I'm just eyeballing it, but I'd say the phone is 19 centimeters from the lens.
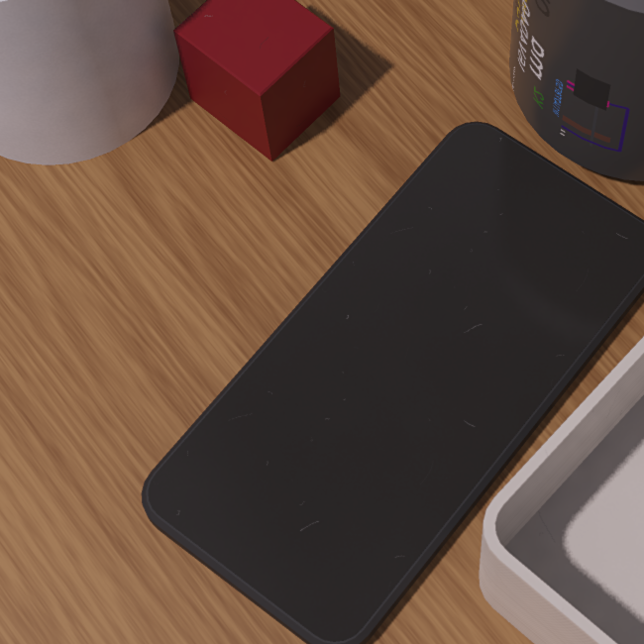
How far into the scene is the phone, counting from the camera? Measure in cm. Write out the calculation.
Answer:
True size ≈ 7.2 cm
Edges: (303, 297), (509, 460)
Size in the image = √((509 − 303)² + (460 − 297)²) = 263 px
Focal length ≈ 1600 px
Depth = focal length × true size / size in the image = 1600 × 7.2 / 263 = 43.8 cm
